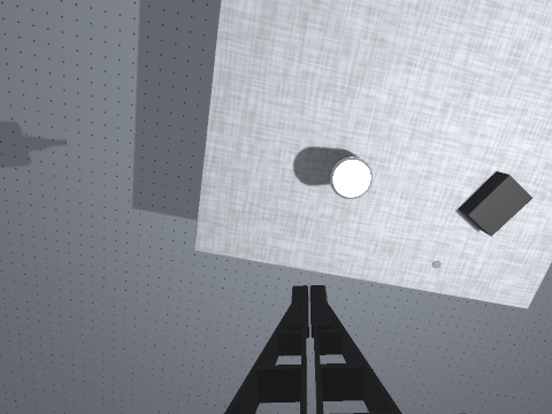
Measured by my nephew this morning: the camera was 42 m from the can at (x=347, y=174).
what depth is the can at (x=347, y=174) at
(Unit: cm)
It looks closer to 41.9 cm, so I'd double-check that 42 m.
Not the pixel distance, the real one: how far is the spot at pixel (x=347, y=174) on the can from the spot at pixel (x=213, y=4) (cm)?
around 121.6 cm
